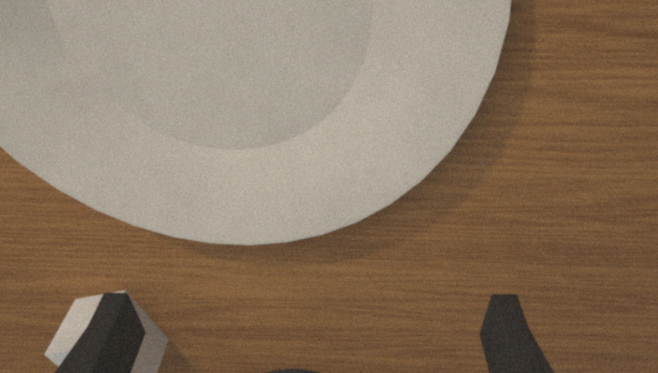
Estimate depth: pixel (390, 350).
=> 0.37 m
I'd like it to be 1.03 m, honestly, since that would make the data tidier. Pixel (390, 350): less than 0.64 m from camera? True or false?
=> True
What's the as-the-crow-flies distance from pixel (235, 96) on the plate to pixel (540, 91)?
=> 0.15 m
